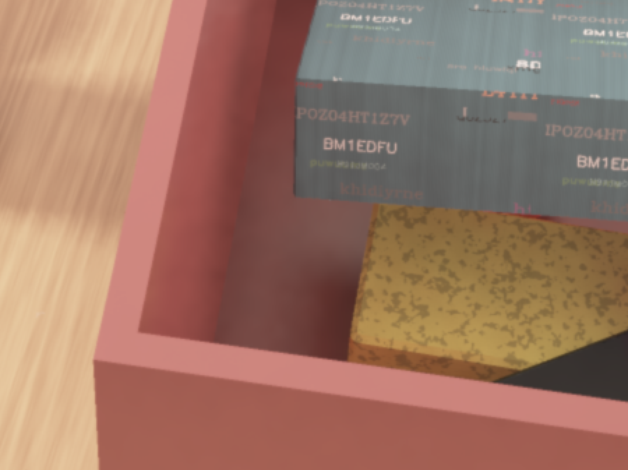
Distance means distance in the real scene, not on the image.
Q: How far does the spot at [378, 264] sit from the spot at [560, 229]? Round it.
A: 6 centimetres
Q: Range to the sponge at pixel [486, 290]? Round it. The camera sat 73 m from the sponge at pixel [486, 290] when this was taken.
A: Roughly 73 centimetres. The 73 m figure must have the wrong number or unit.
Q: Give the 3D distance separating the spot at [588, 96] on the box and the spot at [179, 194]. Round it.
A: 14 centimetres
